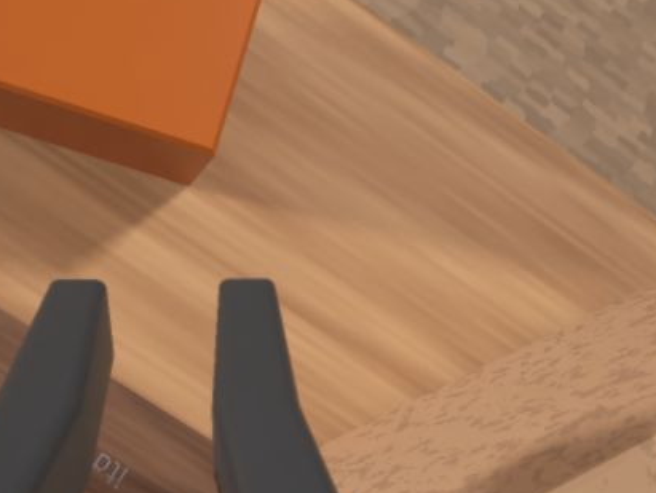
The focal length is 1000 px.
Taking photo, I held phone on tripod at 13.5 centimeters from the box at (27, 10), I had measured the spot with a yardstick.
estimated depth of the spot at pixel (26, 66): 13.5 centimeters
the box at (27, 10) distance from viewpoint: 13.5 centimeters
